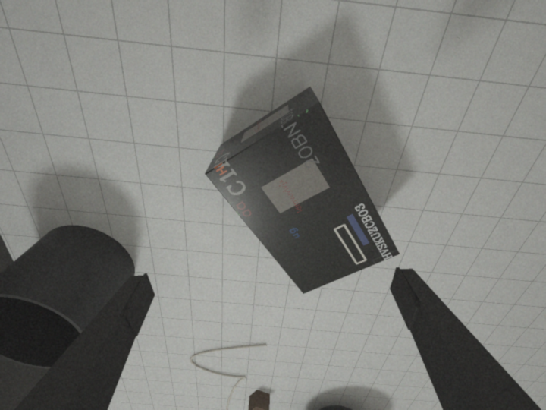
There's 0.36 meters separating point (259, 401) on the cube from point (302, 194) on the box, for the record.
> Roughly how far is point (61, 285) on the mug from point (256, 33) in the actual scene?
0.232 meters
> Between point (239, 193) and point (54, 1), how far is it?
0.167 meters
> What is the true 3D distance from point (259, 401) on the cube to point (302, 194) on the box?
0.36 meters
